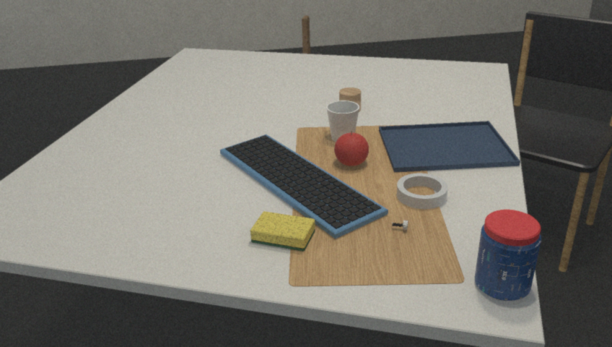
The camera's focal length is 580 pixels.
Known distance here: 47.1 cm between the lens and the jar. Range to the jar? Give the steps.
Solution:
Depth ≈ 47.1 cm, as given
Answer: 47.1 cm
